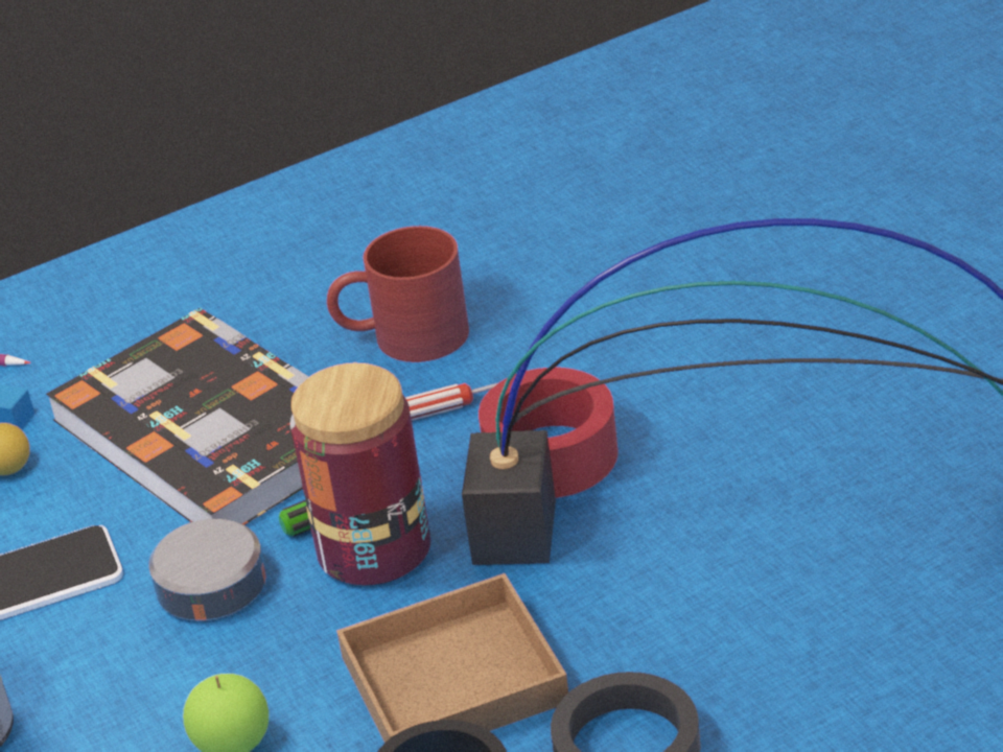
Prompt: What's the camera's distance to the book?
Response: Approx. 1.98 m

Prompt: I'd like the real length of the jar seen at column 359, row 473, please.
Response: Approx. 0.17 m

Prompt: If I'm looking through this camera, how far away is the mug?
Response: Approx. 2.01 m

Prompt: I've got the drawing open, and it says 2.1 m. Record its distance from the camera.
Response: 2.1 m

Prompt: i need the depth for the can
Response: Approx. 1.89 m

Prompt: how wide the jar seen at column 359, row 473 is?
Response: Approx. 0.09 m

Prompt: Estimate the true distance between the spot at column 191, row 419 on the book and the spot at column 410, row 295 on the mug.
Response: Approx. 0.22 m

